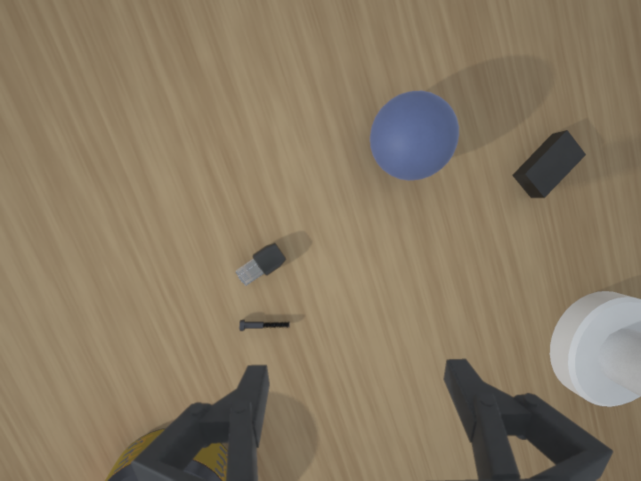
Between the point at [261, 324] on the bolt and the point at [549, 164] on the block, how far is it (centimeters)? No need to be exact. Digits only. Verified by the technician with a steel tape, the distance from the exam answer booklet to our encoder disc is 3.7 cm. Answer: 23
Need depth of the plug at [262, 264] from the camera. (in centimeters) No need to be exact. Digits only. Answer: 22
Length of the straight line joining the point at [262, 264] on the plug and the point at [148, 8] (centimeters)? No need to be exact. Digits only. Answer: 17
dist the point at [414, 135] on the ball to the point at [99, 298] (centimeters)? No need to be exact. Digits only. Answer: 22
